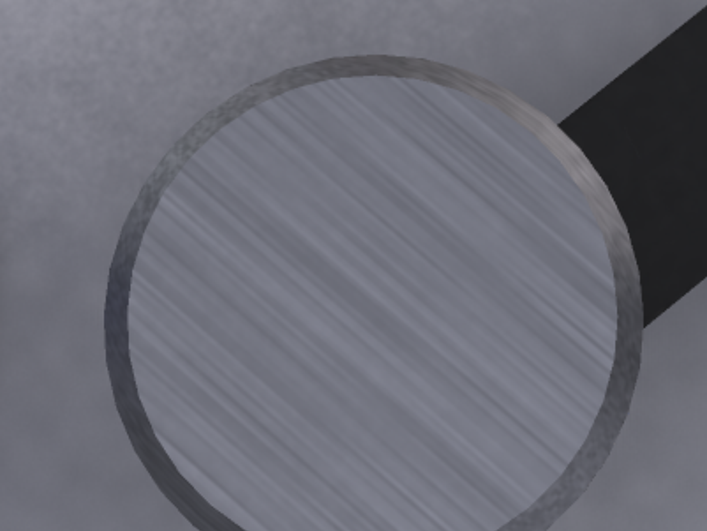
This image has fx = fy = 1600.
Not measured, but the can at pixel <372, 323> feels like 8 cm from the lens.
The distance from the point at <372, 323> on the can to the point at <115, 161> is 13 cm.
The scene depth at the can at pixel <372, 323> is 21 cm.
